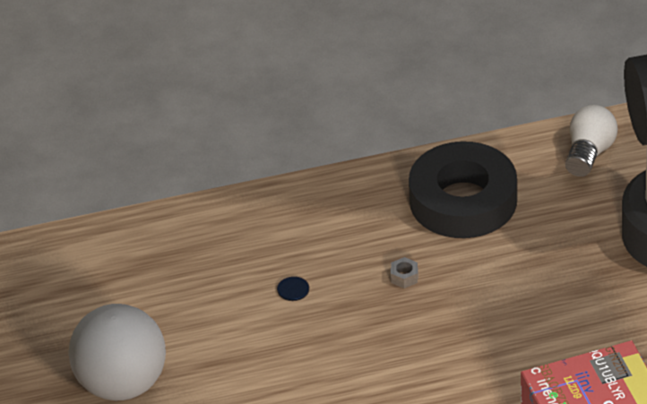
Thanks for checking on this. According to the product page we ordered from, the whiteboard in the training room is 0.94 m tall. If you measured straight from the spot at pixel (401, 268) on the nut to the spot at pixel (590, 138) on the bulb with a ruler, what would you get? approx. 0.15 m
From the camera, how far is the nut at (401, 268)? approx. 2.53 m
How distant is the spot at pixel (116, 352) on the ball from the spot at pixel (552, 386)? approx. 0.26 m
